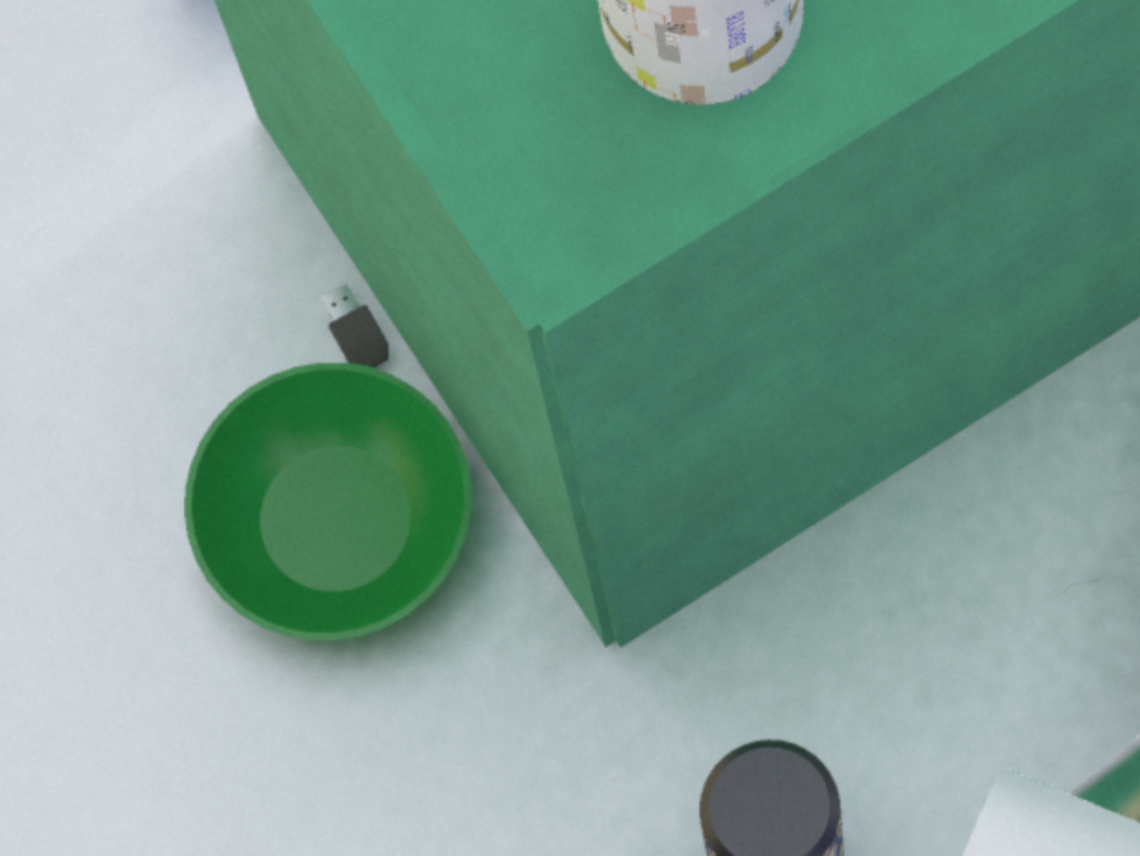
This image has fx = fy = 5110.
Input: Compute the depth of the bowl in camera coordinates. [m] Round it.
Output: About 2.1 meters.
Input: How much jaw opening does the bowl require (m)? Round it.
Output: About 0.1 meters.
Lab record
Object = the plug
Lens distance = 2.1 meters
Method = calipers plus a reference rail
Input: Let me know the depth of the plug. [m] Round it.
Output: 2.1 meters.
